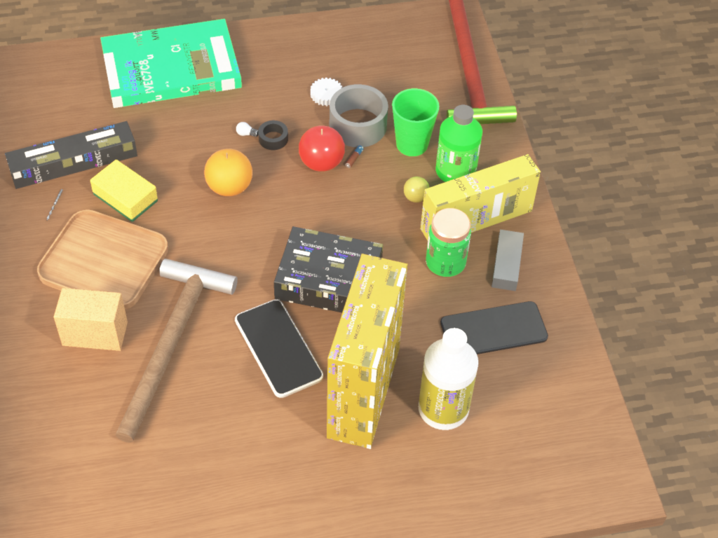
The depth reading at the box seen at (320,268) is 1.79 m.
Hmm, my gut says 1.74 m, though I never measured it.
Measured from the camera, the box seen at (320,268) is 1.79 m away.
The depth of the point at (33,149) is 1.91 m.
